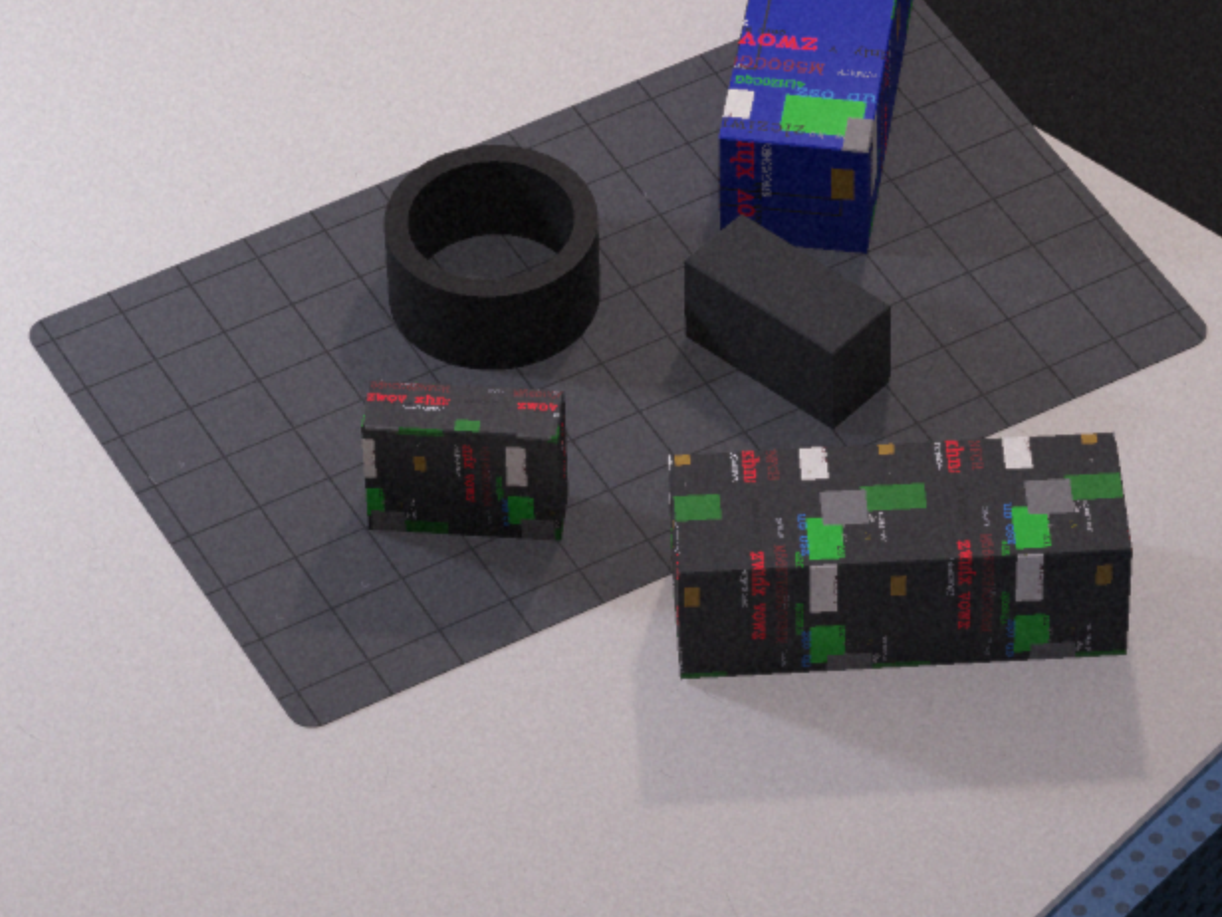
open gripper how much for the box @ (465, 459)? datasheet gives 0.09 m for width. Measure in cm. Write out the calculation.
Actual span = 9.0 cm, as given
There's nothing to calculate: the width is 9.0 cm.
